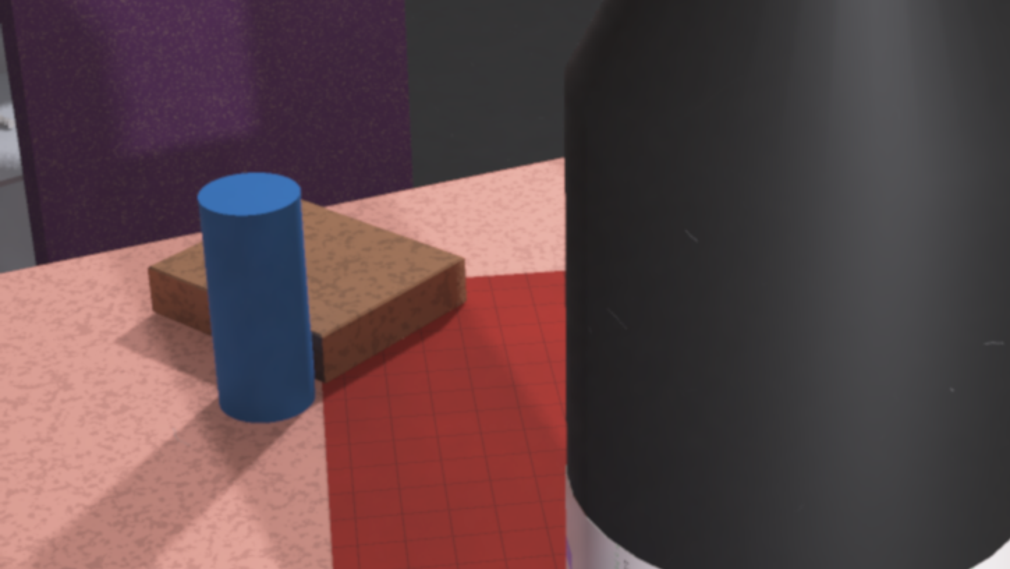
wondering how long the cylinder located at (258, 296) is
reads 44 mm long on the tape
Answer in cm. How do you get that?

Real span = 4.4 cm (given)
There's nothing to calculate: the length is 4.4 cm.
